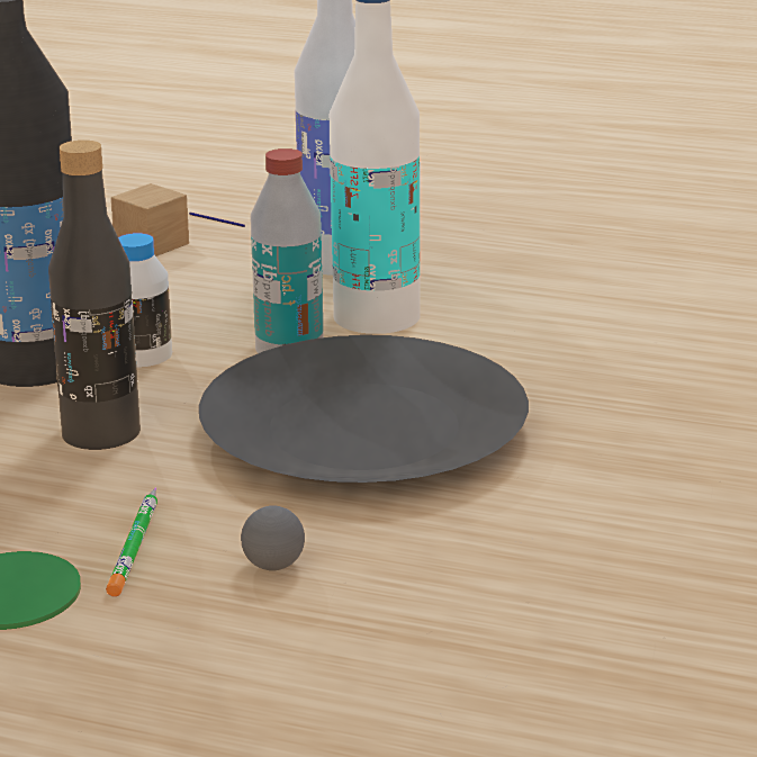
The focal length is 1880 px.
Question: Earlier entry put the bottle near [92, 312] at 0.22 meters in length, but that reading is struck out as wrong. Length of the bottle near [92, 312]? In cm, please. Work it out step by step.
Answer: Distance ≈ 138.4 cm
Edge pixels: (80, 141), (101, 449)
Span in pixels = sqrt((101 - 80)^2 + (449 - 141)^2) = 309 px
Actual span = distance * span in pixels / focal length = 138.4 * 309 / 1880 = 22.7 cm
